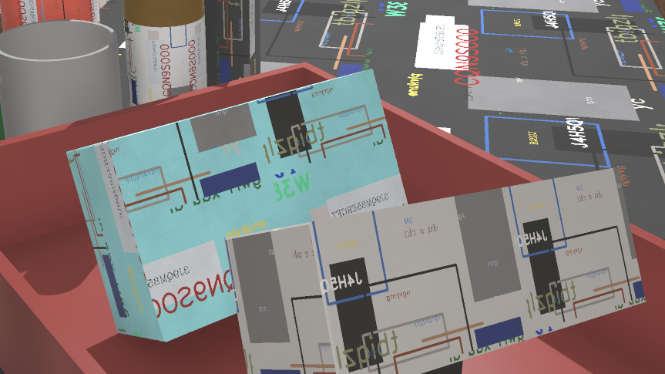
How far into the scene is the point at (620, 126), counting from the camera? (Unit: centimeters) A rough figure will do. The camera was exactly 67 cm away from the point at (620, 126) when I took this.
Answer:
67 cm
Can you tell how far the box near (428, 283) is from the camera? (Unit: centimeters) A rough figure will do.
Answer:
about 33 cm
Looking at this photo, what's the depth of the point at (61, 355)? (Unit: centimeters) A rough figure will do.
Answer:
about 35 cm
